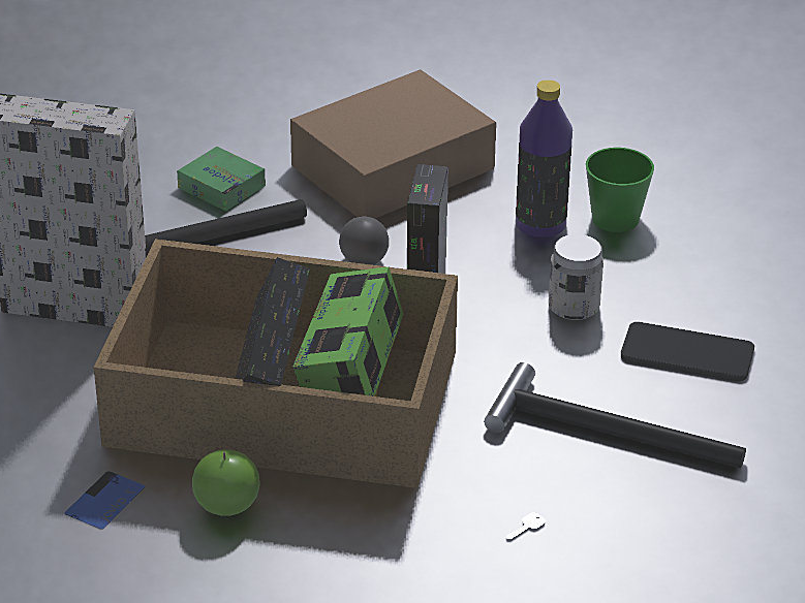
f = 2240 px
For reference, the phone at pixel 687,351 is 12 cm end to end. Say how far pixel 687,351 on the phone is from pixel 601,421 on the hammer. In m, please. 0.15 m.
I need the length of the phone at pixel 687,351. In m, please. 0.12 m.
